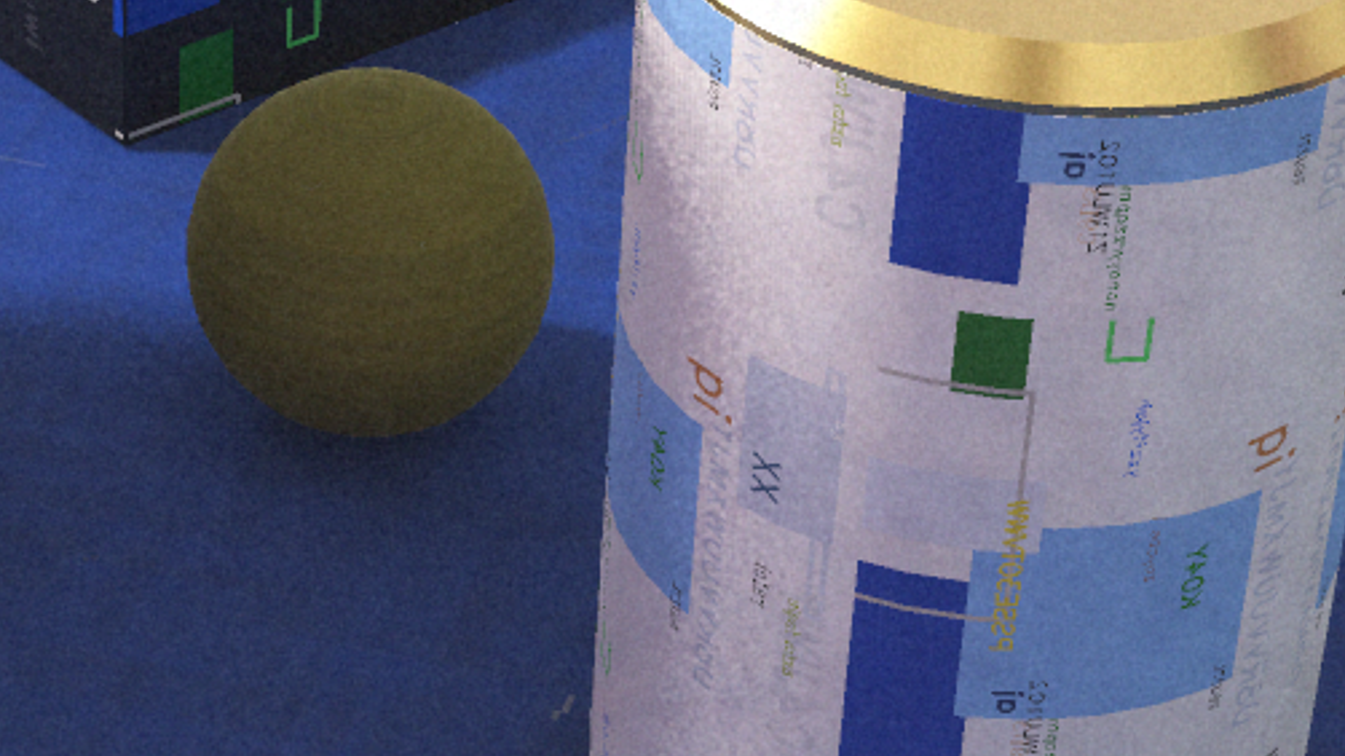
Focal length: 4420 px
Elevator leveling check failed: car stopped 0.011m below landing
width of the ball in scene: 0.042m
